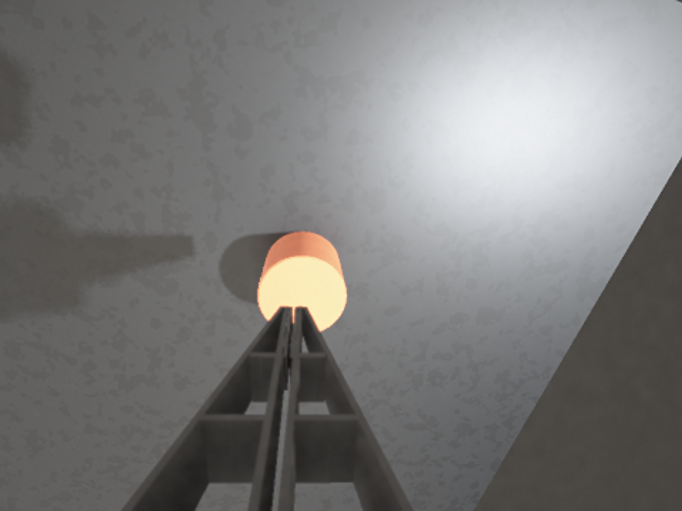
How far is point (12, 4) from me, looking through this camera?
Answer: It's 159 millimeters away.
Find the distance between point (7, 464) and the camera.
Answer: Roughly 261 millimeters.
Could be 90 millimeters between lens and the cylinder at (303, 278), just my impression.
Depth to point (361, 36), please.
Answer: Estimated at 180 millimeters.
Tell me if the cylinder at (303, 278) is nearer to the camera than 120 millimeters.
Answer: no
